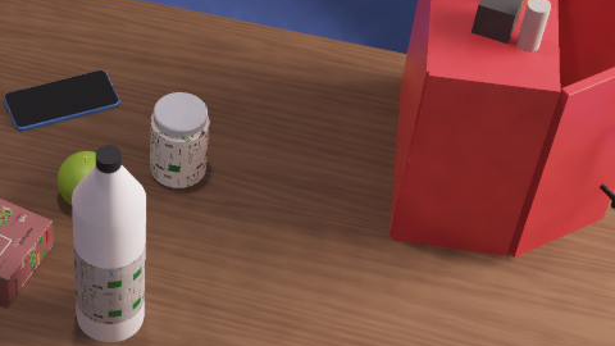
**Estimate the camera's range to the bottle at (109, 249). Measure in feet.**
Approximately 5.6 feet

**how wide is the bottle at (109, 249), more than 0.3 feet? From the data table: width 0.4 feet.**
Yes

